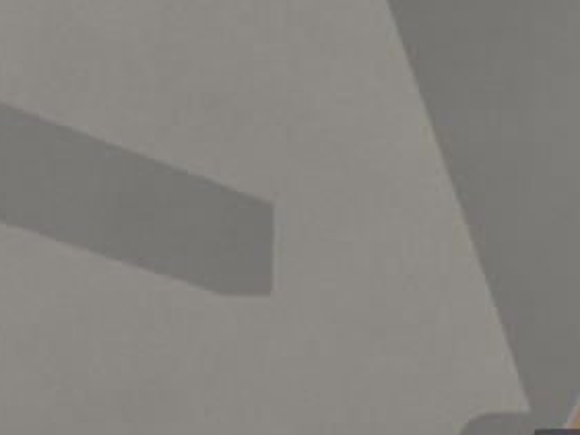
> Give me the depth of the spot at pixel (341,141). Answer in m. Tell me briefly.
Its depth is about 0.122 metres.
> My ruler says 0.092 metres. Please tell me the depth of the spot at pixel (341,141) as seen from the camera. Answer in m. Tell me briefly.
Depth: 0.092 metres.
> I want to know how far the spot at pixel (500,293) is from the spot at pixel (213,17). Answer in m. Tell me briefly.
0.036 metres
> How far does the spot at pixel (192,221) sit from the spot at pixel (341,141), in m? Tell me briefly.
Straight line: 0.015 metres.
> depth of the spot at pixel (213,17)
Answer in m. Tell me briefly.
It's 0.086 metres away.
